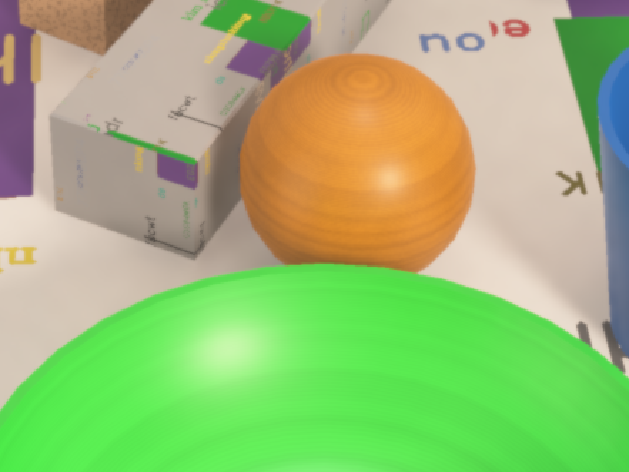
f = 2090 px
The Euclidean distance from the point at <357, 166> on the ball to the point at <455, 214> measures 0.035 m.
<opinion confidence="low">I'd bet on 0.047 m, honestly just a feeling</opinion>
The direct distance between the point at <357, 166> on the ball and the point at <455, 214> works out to 0.035 m.
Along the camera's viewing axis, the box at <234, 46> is 0.623 m out.
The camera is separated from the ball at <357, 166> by 0.558 m.
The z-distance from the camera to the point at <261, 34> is 0.628 m.
